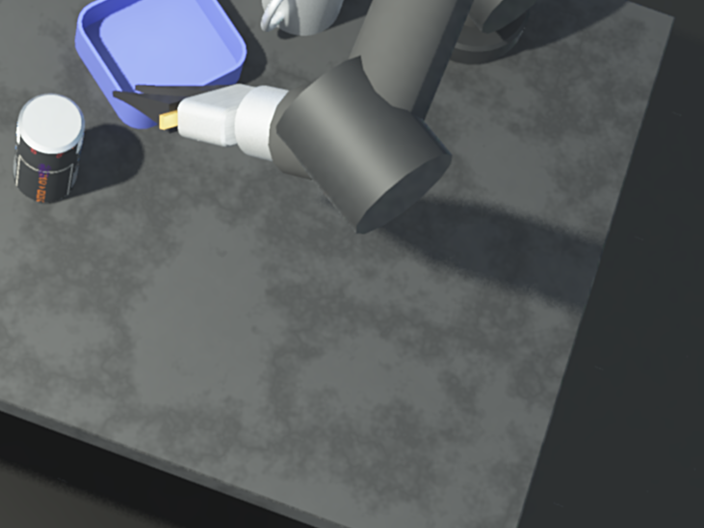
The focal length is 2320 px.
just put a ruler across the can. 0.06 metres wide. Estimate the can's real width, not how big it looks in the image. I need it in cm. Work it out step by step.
Actual size = 6.0 cm, as given
There's nothing to calculate: the width is 6.0 cm.
